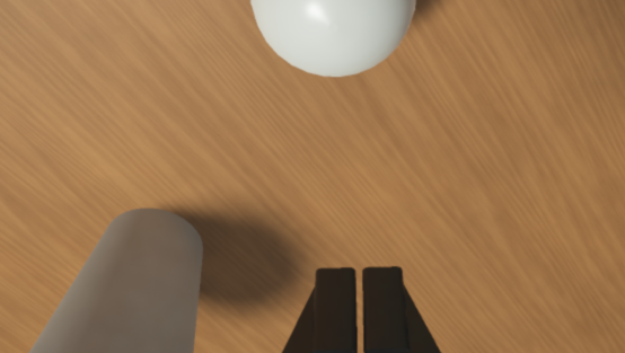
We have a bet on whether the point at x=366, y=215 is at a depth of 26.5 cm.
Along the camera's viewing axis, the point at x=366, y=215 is 32.7 cm out.
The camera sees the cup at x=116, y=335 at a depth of 25.6 cm.
